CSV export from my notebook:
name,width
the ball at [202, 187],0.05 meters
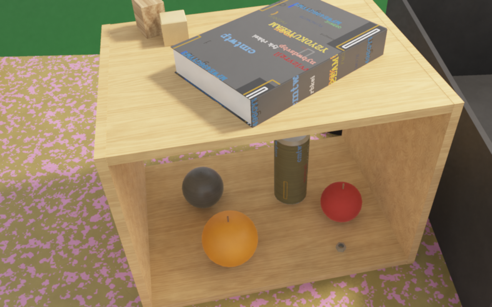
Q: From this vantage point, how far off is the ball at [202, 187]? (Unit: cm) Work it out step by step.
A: Physical size ≈ 5.0 cm (as stated)
Opposite edges: (188, 202), (217, 172)
Apparent size = √((217 − 188)² + (202 − 172)²) = 42 px
Focal length ≈ 490 px
Distance = focal length × physical size ÷ apparent size = 490 × 5.0 ÷ 42 = 58.3 cm
